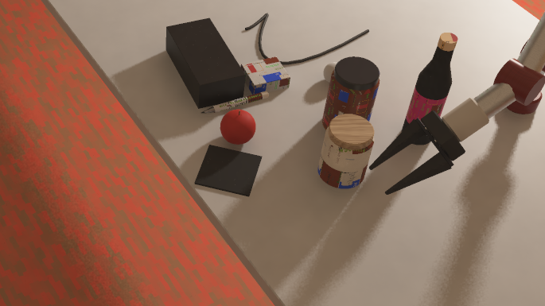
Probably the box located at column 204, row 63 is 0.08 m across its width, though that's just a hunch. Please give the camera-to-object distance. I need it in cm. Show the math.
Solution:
True size ≈ 11.1 cm
Opposite edges: (180, 75), (228, 48)
Apparent size = sqrt((228 - 180)^2 + (75 - 48)^2) = 55 px
Focal length ≈ 830 px
Depth = focal length * true size / apparent size = 830 * 11.1 / 55 = 167.5 cm
